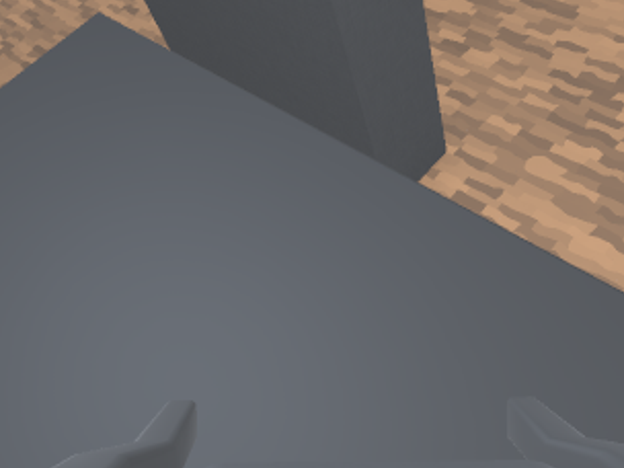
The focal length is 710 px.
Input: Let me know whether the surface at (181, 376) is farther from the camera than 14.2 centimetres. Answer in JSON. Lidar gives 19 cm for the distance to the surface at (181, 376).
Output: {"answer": true}
